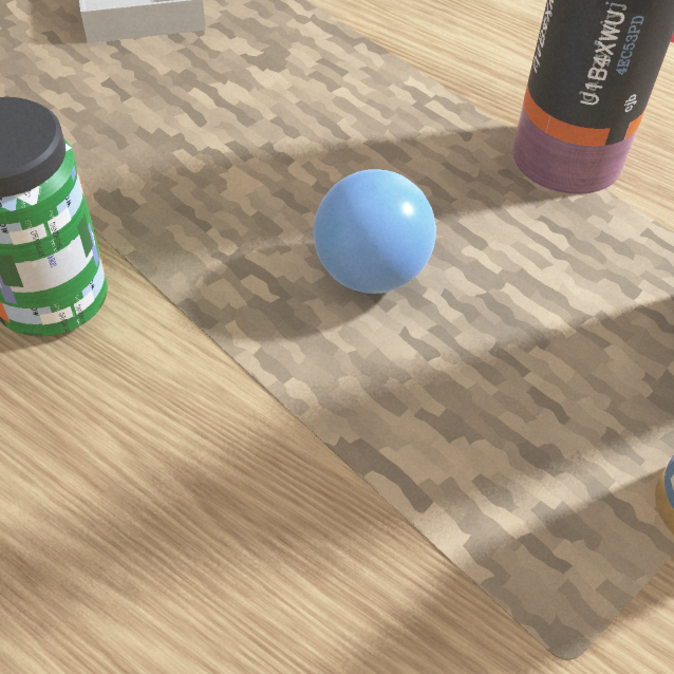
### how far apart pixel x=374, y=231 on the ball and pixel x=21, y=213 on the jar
0.181m.

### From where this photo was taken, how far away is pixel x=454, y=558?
0.438m.

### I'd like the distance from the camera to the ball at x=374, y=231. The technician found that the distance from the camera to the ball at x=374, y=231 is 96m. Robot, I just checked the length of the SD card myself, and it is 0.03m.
It looks closer to 0.491m, so I'd double-check that 96m.

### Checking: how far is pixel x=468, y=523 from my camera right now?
0.45m.

